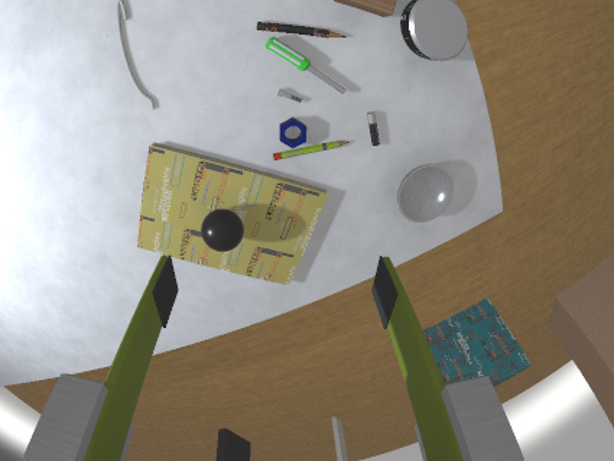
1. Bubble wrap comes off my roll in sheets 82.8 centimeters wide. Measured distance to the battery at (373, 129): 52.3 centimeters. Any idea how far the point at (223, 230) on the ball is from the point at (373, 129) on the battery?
30.8 centimeters.
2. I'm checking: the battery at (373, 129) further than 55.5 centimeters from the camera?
No.
